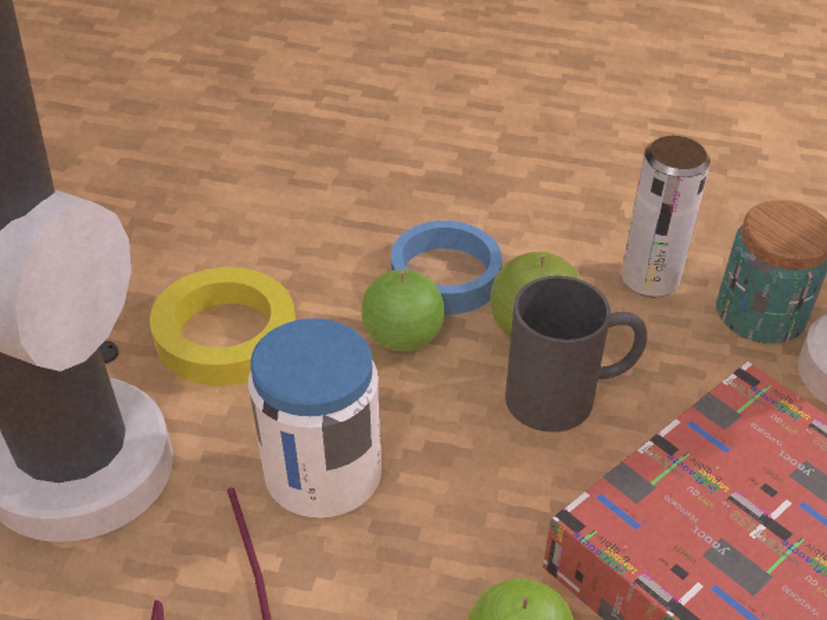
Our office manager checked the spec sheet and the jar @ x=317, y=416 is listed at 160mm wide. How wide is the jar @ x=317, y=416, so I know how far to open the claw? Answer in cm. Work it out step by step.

True span = 16.0 cm, as given
So the width is 16.0 cm.
